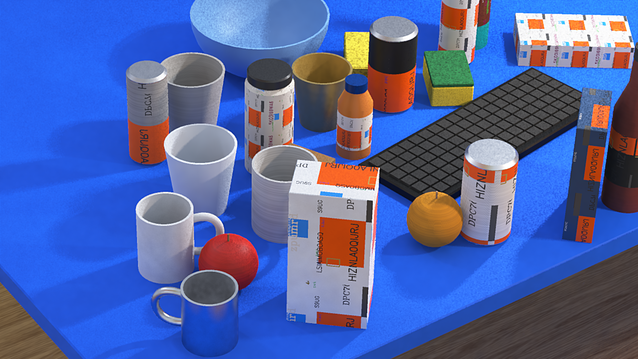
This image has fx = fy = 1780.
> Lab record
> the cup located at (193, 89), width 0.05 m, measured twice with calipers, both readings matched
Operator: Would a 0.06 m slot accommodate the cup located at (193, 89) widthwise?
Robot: Yep
